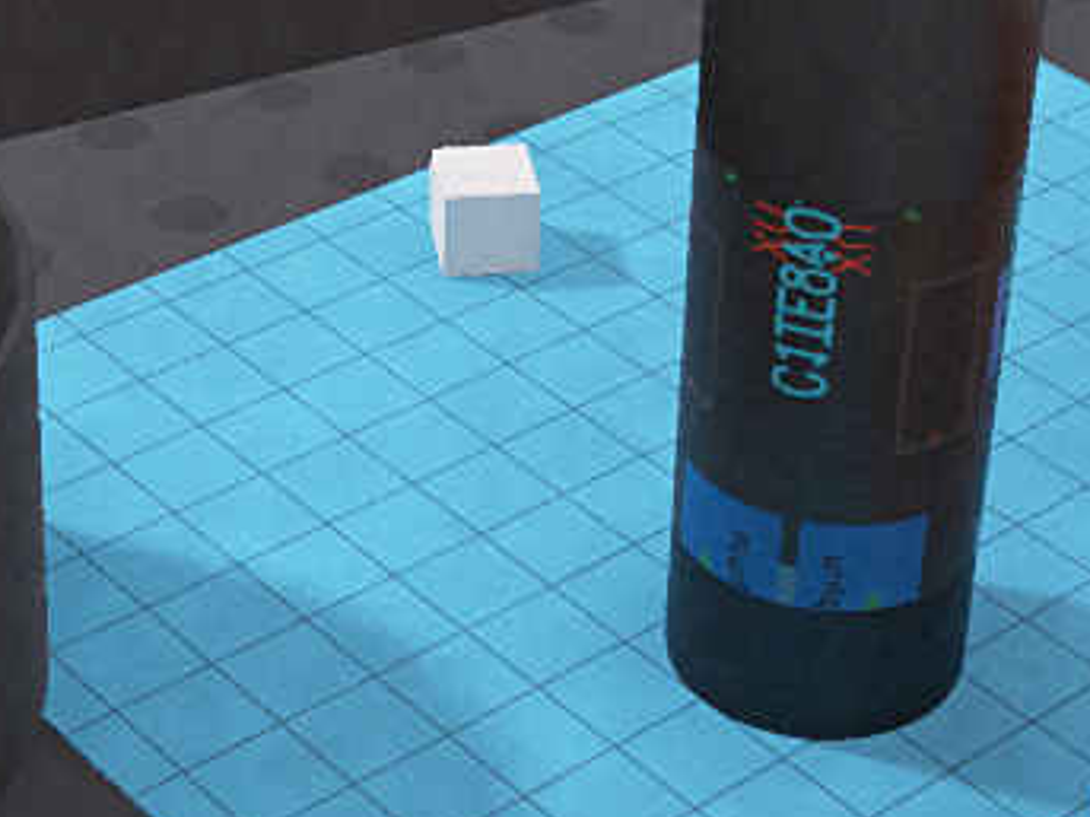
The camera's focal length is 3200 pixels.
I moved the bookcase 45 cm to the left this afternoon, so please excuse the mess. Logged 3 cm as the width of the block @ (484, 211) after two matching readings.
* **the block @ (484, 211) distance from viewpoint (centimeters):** 91
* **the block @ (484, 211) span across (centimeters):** 3
